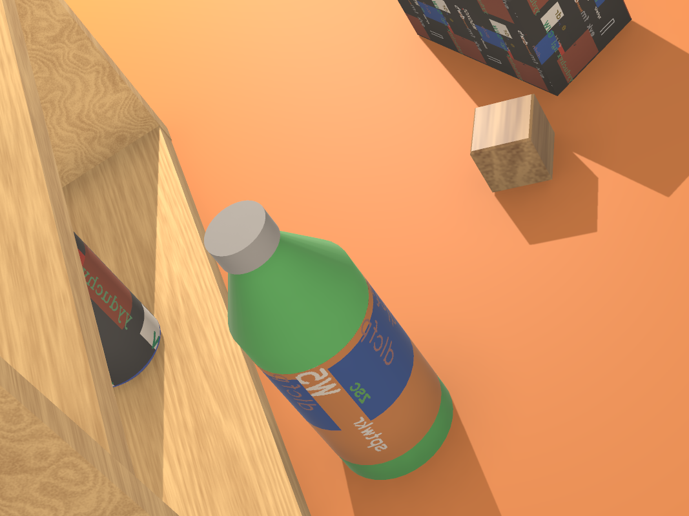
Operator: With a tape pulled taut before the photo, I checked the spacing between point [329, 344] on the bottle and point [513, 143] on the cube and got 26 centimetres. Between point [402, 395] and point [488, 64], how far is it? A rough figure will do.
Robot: About 37 centimetres
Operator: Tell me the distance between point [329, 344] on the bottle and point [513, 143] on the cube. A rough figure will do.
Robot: 26 centimetres
